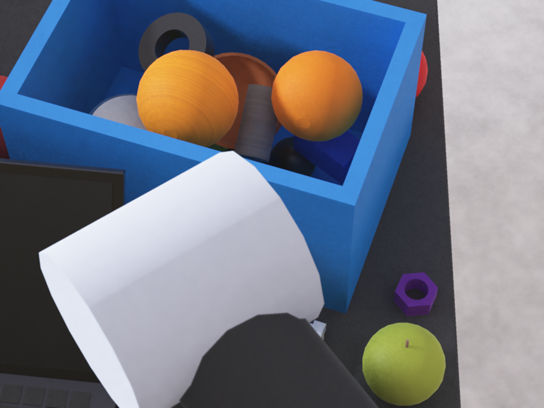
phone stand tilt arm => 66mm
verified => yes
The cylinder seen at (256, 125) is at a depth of 1123mm.
